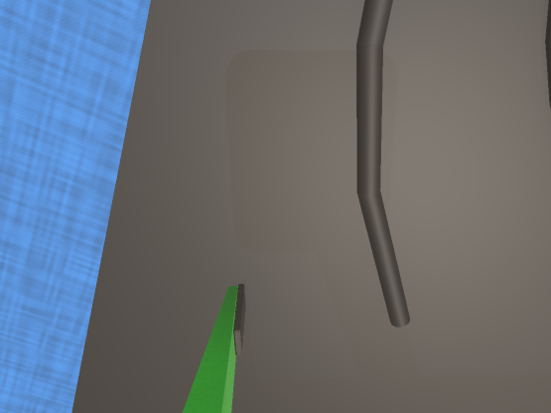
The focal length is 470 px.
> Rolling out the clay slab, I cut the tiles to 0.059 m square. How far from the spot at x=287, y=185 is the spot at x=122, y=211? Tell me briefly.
Close to 0.045 m.
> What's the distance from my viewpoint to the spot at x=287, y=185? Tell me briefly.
0.124 m.
